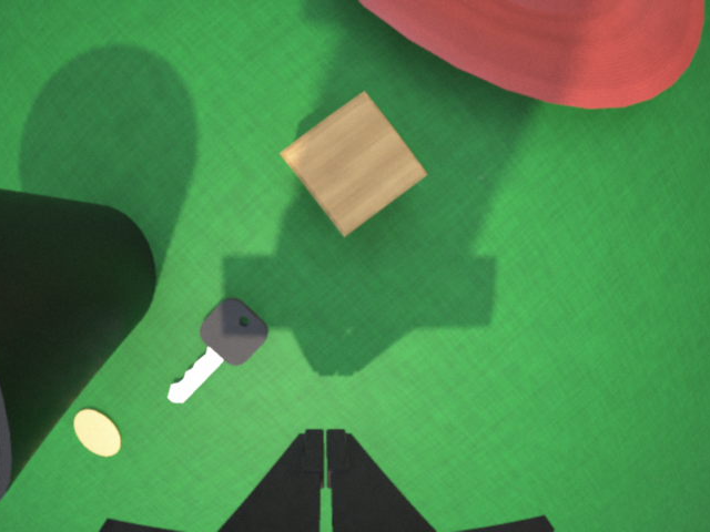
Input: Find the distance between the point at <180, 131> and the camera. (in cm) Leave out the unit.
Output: 13.4
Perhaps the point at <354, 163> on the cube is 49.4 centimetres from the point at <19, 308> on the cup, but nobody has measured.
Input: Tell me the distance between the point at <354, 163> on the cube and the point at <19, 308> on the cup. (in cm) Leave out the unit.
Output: 8.9
